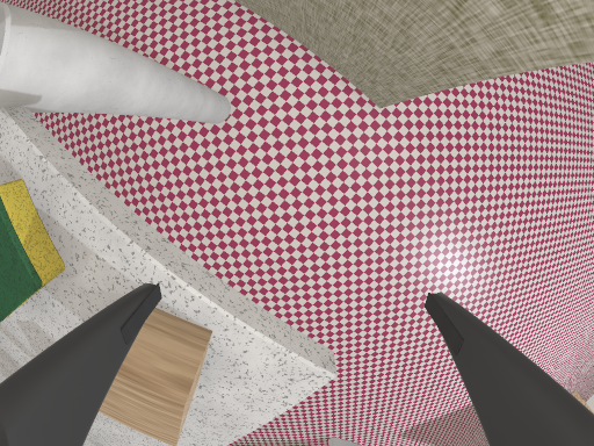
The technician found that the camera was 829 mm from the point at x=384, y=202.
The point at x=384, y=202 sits 829 mm from the camera.
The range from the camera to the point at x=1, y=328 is 177 mm.
